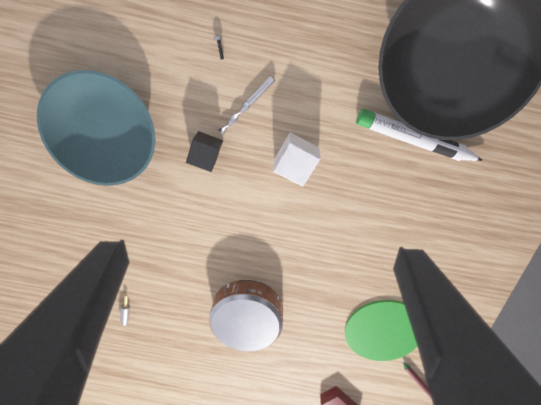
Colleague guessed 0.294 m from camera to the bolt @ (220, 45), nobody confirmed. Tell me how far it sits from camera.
0.366 m
